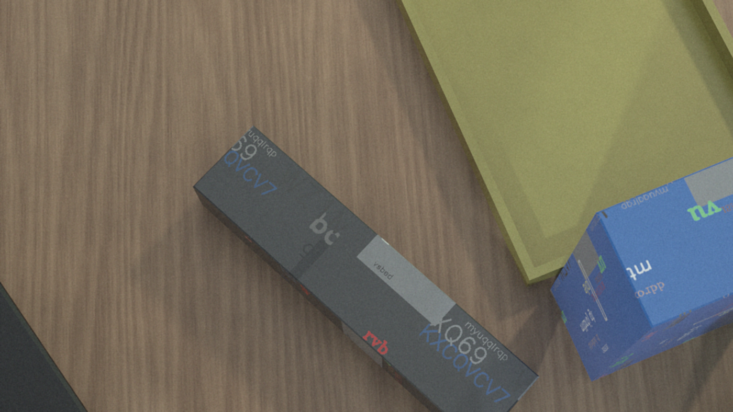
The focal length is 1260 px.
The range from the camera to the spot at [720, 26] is 0.722 m.
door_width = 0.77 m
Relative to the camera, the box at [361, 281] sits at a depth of 0.664 m.
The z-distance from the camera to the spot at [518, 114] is 0.725 m.
